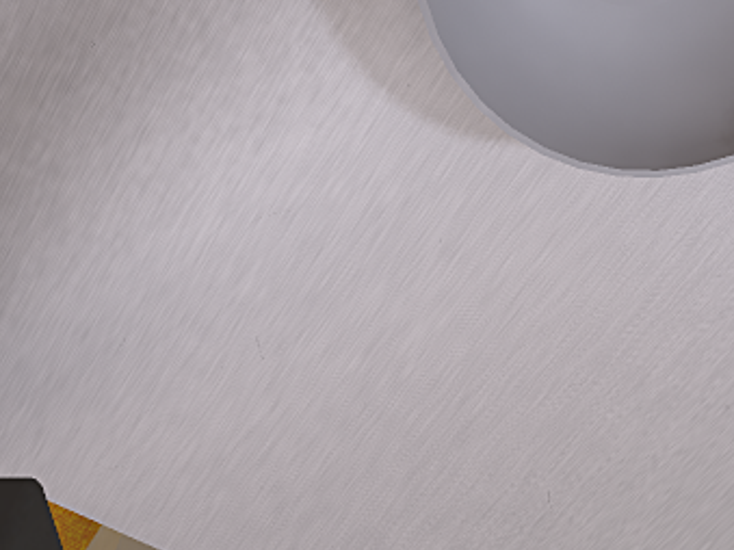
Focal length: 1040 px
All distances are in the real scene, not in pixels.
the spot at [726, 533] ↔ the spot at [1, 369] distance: 381 mm
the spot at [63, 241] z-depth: 490 mm
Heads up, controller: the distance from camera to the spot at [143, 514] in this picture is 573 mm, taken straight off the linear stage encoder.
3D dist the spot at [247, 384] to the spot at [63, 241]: 111 mm
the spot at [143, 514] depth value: 573 mm
